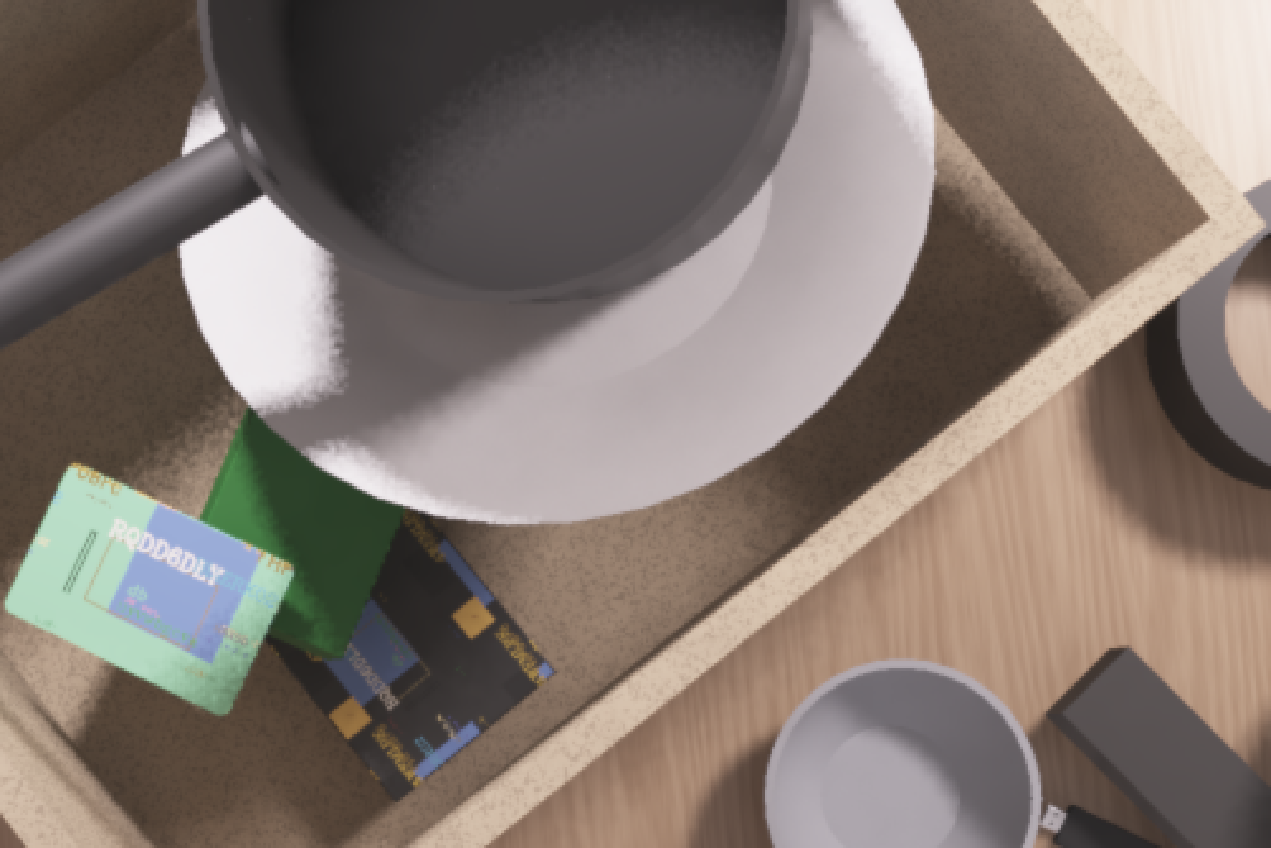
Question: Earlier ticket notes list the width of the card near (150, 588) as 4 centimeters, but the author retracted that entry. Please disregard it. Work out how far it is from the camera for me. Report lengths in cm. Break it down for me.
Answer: Real size ≈ 5.4 cm
Edge pixels: (114, 662), (185, 513)
Apparent size = √((185 − 114)² + (662 − 513)²) = 165 px
Focal length ≈ 2940 px
Distance = focal length × real size / apparent size = 2940 × 5.4 / 165 = 96.2 cm
